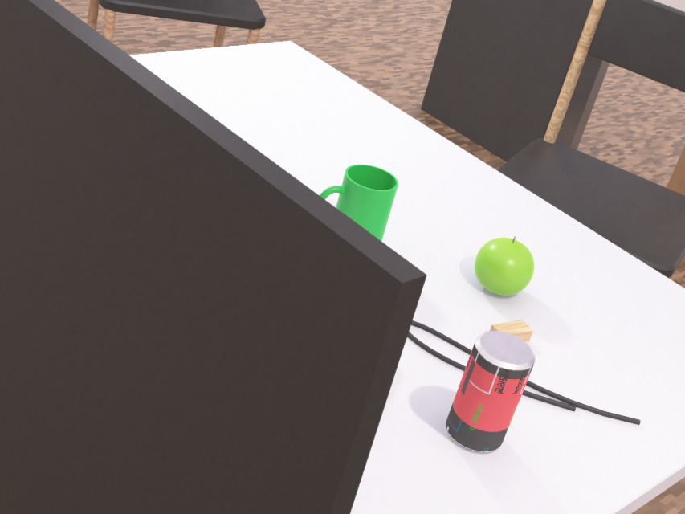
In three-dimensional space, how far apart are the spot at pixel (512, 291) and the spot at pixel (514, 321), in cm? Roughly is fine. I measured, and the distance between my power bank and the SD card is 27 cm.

Around 7 cm

